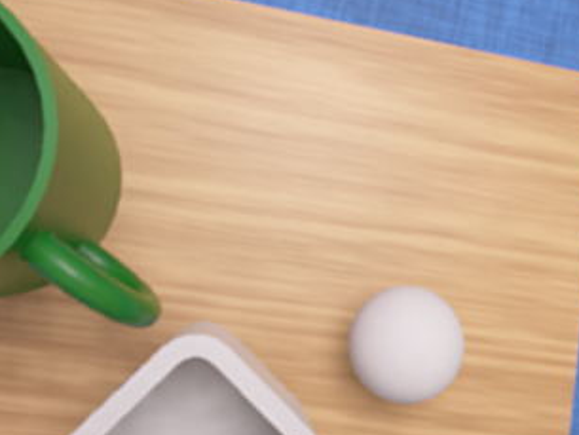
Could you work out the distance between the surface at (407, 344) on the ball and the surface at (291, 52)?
roughly 5in

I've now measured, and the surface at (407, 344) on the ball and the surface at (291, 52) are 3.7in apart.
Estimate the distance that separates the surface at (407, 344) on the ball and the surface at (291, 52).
3.7in

